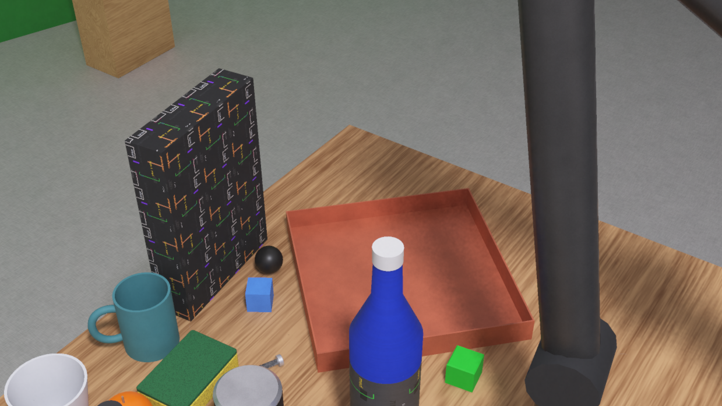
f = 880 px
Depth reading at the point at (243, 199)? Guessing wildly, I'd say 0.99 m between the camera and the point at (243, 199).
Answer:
1.193 m.
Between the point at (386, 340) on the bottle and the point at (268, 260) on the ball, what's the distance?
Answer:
0.385 m.
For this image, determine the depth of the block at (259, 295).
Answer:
1.158 m.
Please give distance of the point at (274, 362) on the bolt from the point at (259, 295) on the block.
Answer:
0.103 m.
